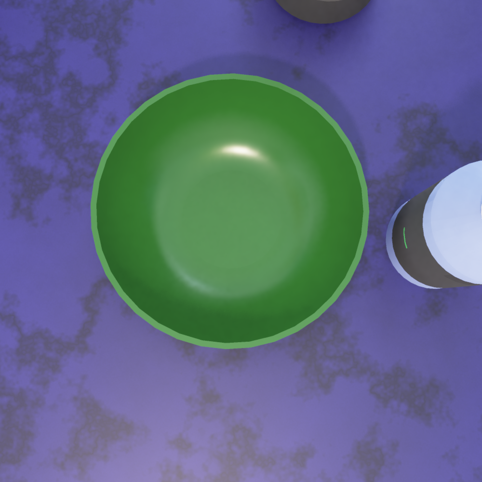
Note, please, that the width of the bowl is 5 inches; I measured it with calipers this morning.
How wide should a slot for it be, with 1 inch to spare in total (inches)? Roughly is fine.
6 inches
